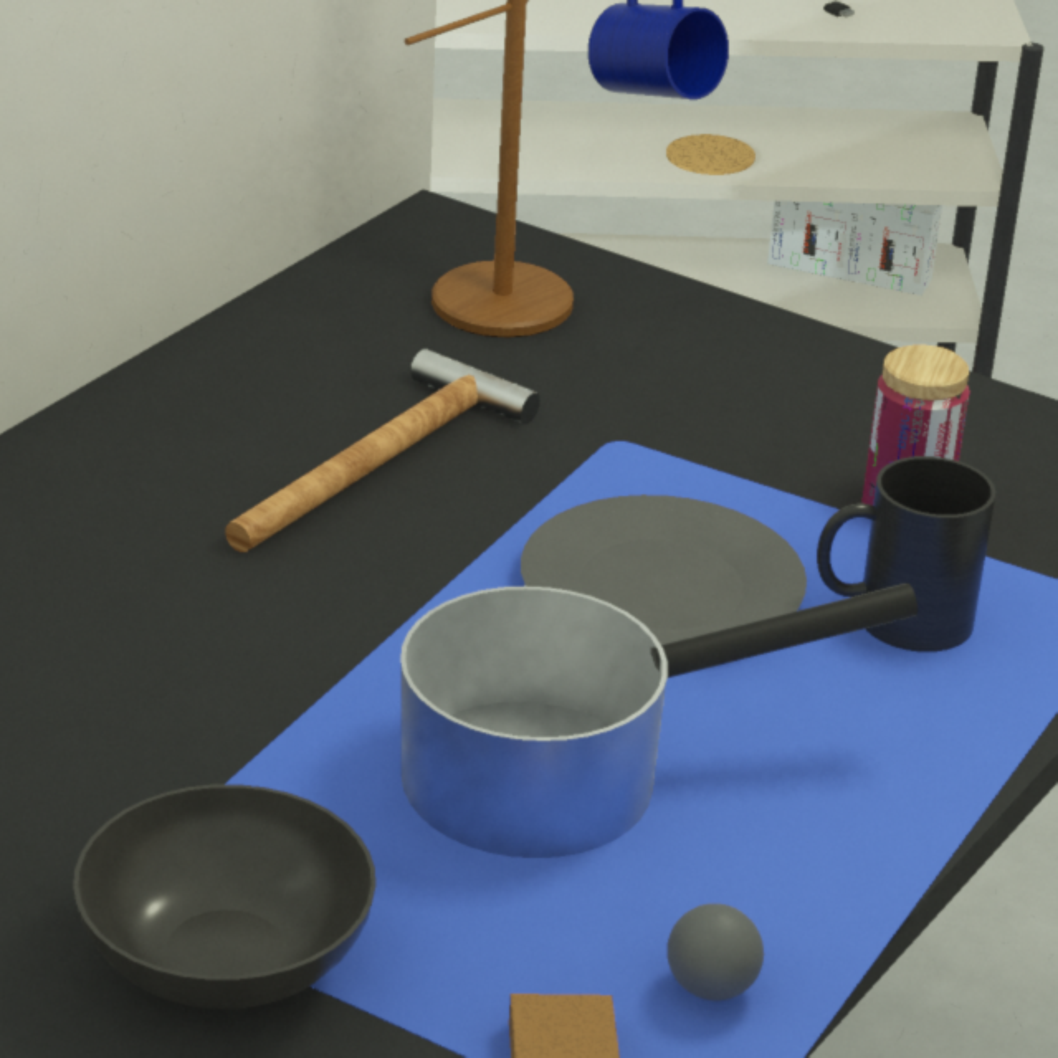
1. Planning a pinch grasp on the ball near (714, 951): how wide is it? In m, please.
0.06
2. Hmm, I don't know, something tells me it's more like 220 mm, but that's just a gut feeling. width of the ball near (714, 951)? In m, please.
0.06
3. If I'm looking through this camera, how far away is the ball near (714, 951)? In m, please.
1.6
